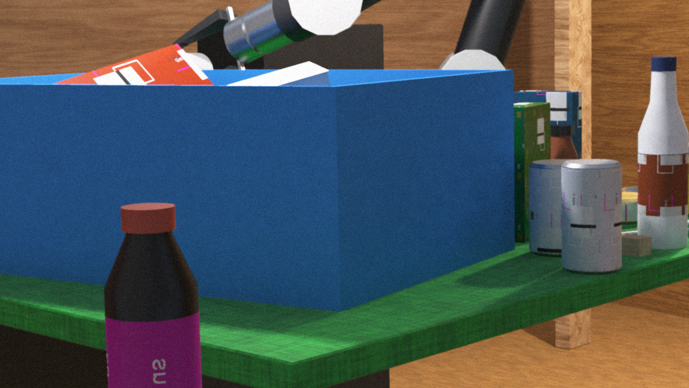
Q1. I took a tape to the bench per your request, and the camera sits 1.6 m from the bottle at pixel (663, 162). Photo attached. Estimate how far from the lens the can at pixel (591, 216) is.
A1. About 1.45 m.

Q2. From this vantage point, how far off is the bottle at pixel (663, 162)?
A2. 1.6 m.

